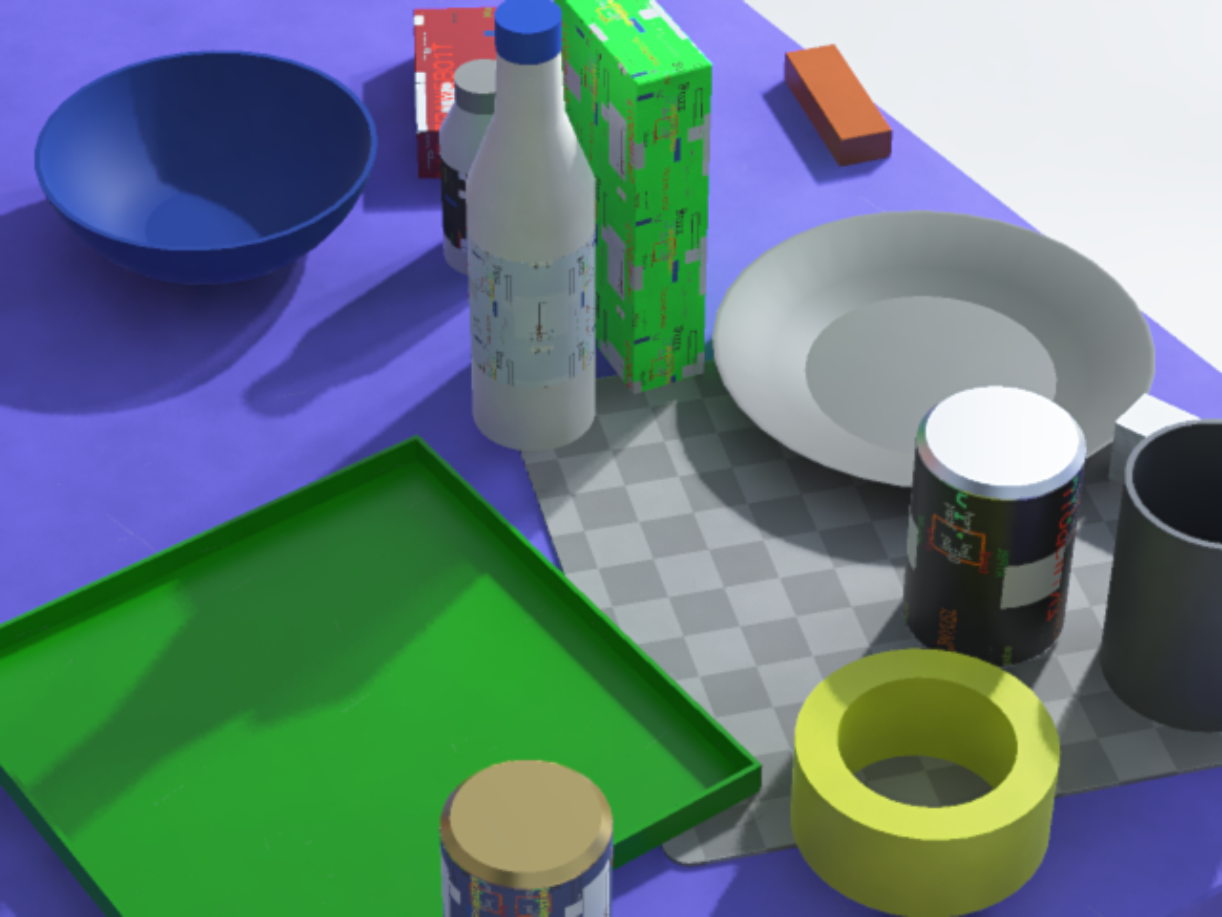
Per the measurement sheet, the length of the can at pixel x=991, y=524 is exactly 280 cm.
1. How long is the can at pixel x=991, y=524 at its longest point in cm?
280 cm can't be right. It looks like about 12 cm.
